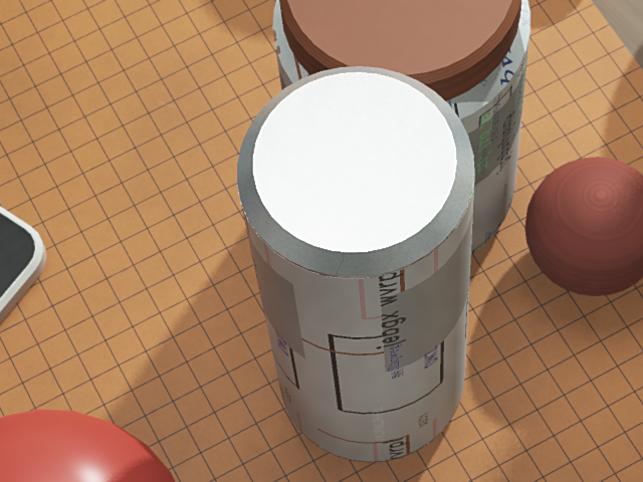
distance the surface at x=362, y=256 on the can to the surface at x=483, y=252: 15.1 cm.
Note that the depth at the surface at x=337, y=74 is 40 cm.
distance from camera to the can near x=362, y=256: 38.1 cm.
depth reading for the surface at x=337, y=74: 40 cm.
